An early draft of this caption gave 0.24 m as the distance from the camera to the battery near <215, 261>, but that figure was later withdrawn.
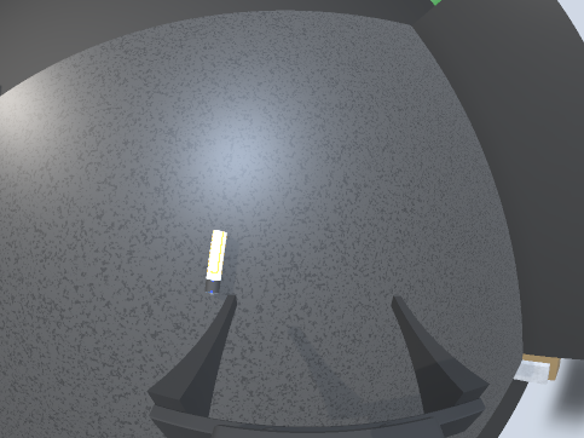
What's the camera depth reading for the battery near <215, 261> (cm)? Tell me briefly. 16.8 centimetres, roughly.
